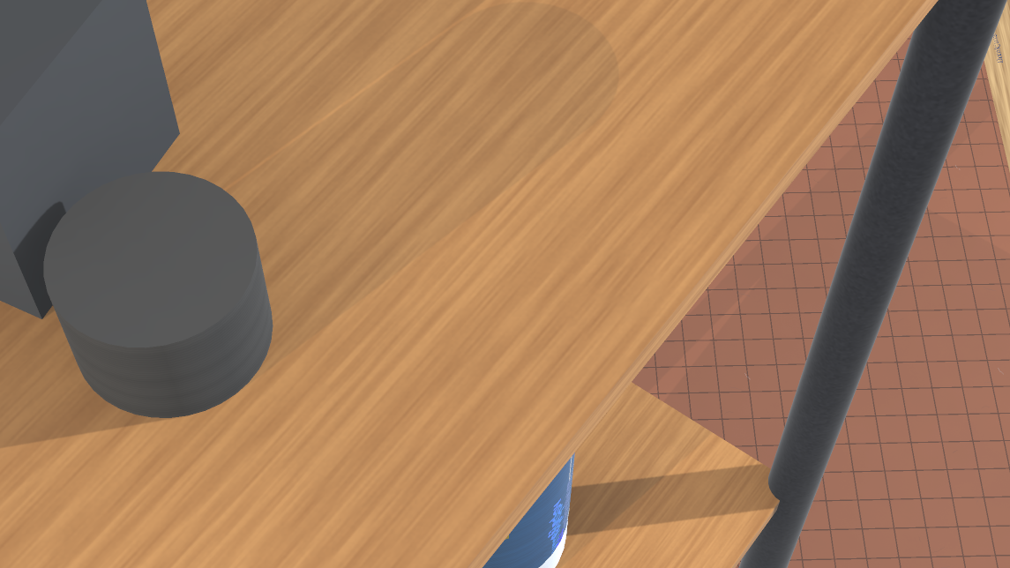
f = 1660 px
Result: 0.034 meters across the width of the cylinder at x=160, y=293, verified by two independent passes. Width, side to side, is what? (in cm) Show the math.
Real size ≈ 3.4 cm (given)
No estimate is needed, so the answer is 3.4 cm.
